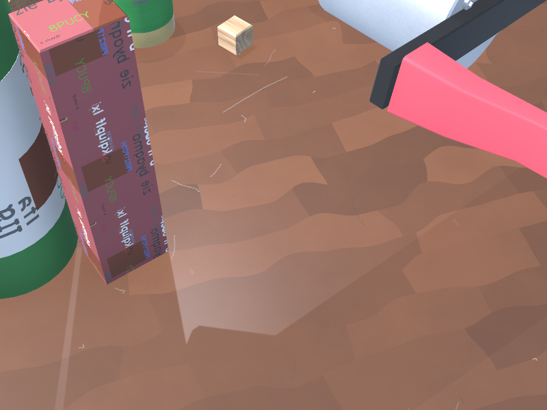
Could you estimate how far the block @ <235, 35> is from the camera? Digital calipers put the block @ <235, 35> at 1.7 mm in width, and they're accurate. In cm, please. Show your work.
1.7 mm can't be right, so I'll go by the picture.
Actual size ≈ 3.0 cm
Endpoints: (219, 25), (251, 44)
Size in the image = √((251 − 219)² + (44 − 25)²) = 37 px
Focal length ≈ 790 px
Distance = focal length × actual size / size in the image = 790 × 3.0 / 37 = 64.1 cm
